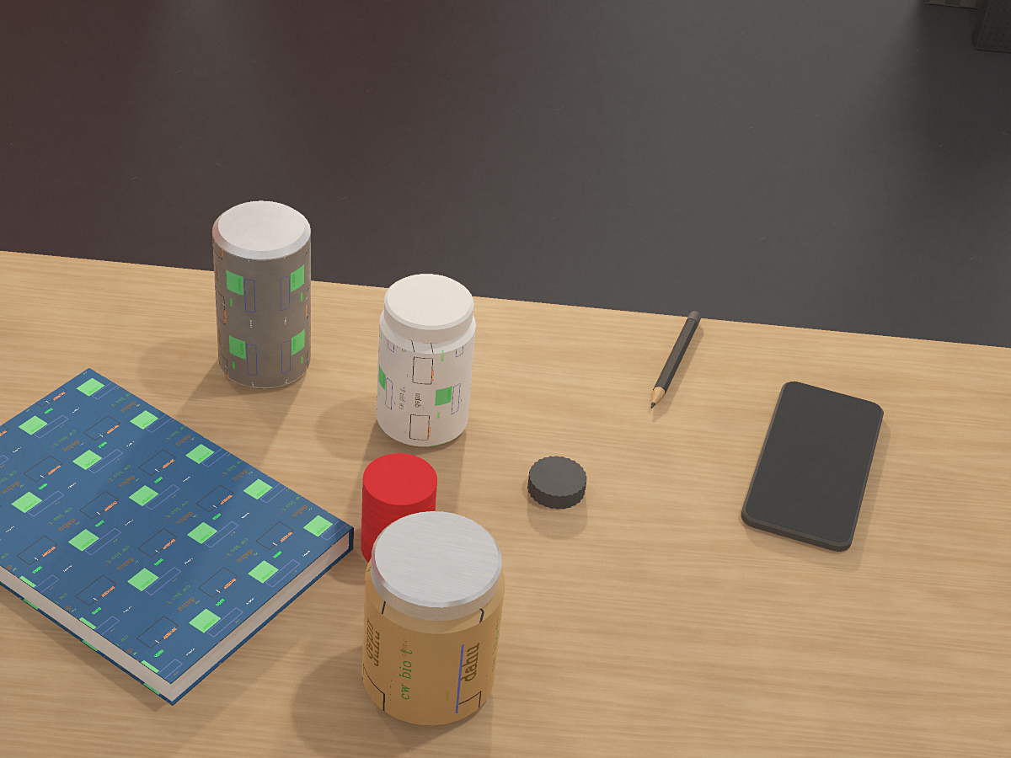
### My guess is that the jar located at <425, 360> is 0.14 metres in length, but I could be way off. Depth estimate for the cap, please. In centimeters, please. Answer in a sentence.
It's roughly 110.6cm from the lens.

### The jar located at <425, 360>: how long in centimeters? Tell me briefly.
Looks like 11.9cm.

